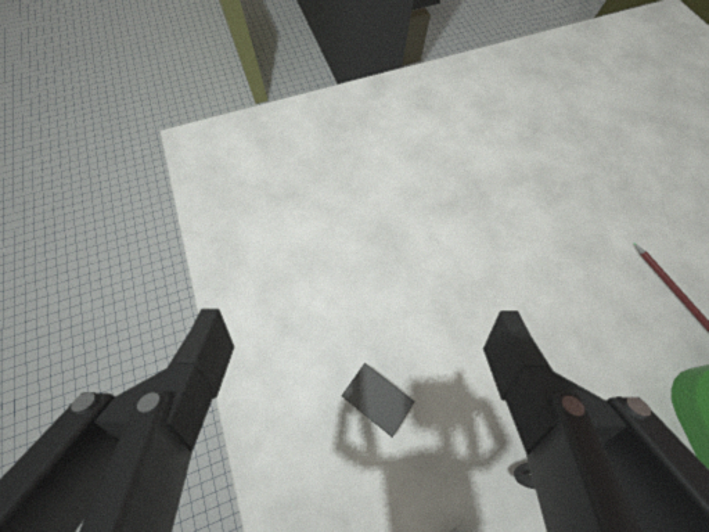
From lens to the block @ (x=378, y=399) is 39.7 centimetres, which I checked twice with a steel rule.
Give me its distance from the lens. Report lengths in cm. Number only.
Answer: 39.7
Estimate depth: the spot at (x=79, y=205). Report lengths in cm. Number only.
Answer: 149.6
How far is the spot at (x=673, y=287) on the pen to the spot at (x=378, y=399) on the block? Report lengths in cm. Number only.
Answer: 49.8
